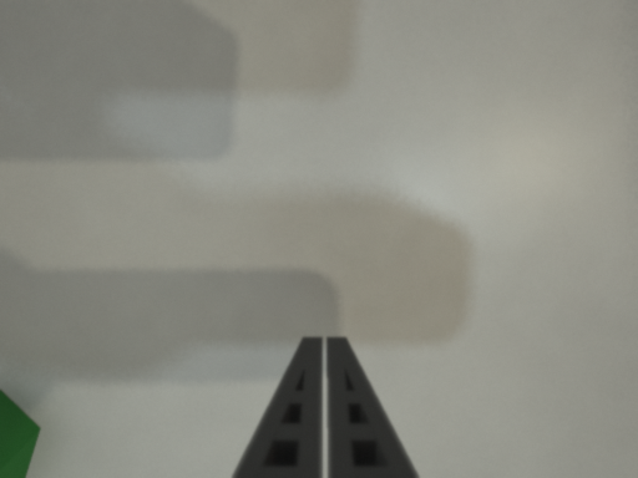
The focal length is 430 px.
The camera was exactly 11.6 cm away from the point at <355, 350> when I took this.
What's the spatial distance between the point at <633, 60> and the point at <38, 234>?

I get 14.8 cm.

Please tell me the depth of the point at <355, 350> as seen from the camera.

No need to estimate: it's 11.6 cm.

